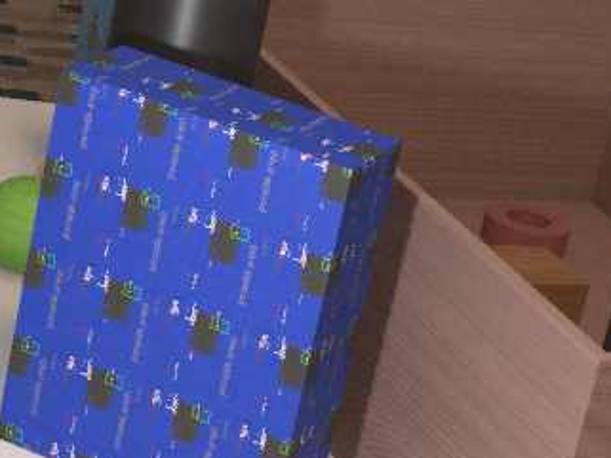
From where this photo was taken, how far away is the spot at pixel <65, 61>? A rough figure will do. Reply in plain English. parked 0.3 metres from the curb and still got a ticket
Looks like 4.1 metres.
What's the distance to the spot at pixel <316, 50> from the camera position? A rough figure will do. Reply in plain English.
About 1.8 metres.
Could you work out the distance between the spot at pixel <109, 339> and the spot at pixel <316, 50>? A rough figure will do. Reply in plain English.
Around 0.5 metres, point to point.
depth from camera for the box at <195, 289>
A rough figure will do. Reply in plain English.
Estimated at 1.3 metres.
